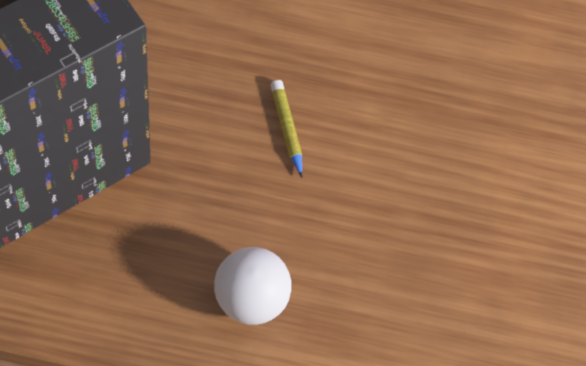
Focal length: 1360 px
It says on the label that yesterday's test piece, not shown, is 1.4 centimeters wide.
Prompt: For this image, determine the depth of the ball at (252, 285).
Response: 98.4 centimeters

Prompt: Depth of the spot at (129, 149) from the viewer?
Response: 102.9 centimeters

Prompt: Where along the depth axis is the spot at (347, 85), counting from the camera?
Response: 111.9 centimeters

